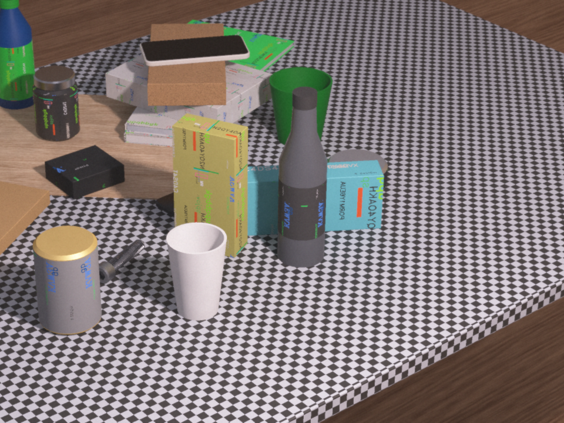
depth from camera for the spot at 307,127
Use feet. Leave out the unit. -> 5.7
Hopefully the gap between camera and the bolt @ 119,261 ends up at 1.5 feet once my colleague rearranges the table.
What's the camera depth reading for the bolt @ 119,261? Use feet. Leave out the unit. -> 5.8
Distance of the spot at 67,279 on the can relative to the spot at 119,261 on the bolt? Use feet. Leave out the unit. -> 0.5
